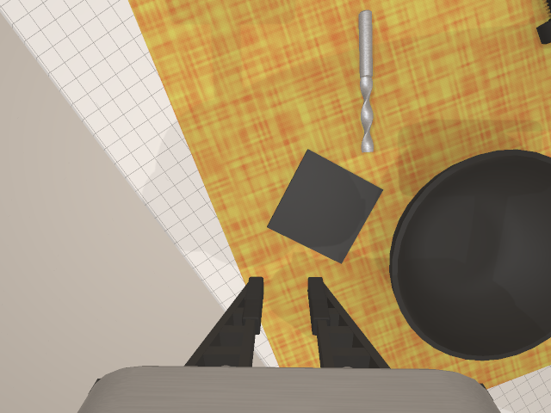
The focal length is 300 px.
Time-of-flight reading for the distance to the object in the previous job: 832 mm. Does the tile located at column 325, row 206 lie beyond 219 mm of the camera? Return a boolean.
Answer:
false
